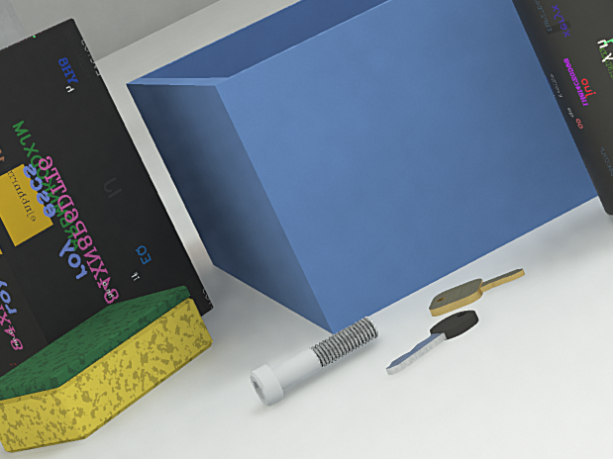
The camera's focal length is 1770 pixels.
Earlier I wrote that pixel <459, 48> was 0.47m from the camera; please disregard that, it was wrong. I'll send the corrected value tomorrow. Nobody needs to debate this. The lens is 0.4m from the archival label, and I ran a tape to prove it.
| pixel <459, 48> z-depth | 0.773m. |
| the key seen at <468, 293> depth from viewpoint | 0.72m. |
